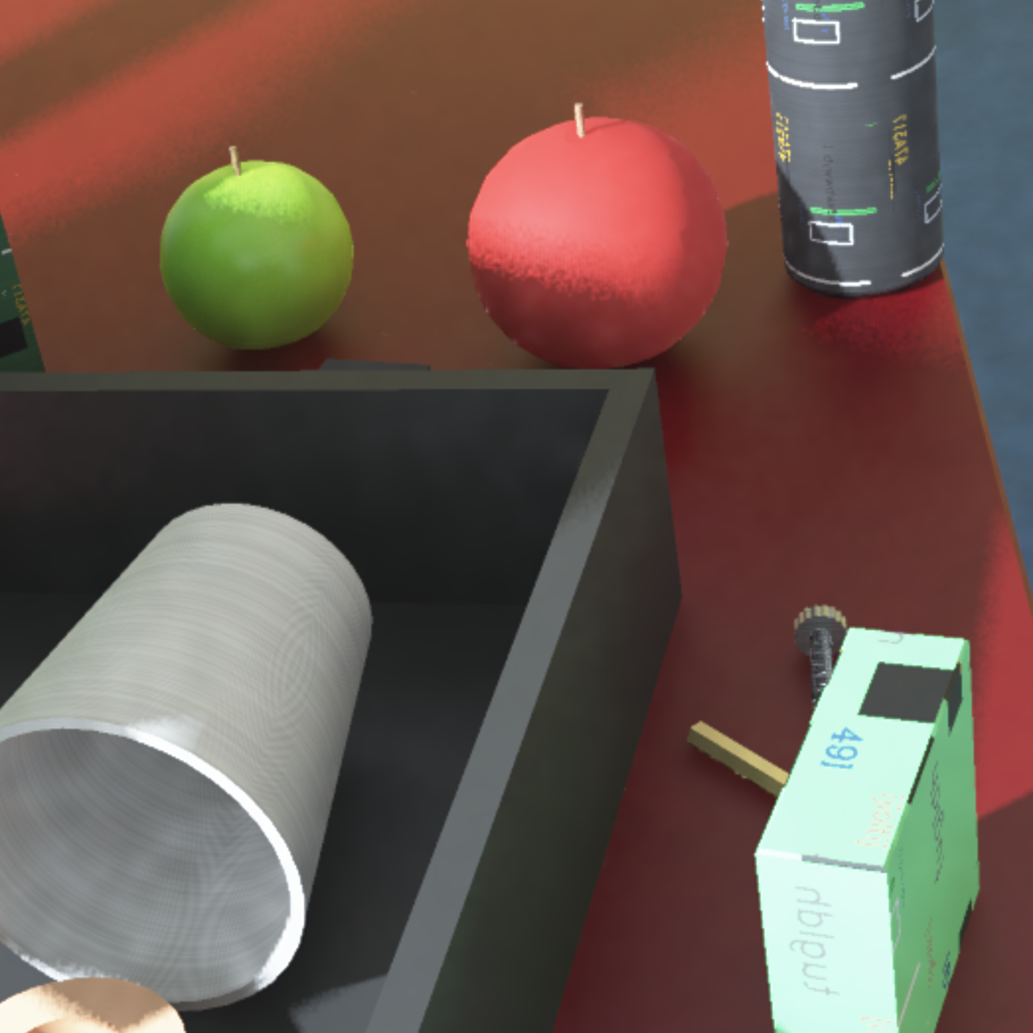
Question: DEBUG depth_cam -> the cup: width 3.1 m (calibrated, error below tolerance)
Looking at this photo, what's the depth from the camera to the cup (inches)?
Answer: approx. 24.7 in

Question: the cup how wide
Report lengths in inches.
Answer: Roughly 3.1 in. The 3.1 m figure must have the wrong number or unit.

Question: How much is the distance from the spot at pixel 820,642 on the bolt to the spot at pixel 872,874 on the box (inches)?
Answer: approx. 6.9 in

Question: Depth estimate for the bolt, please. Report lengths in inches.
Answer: approx. 25.9 in

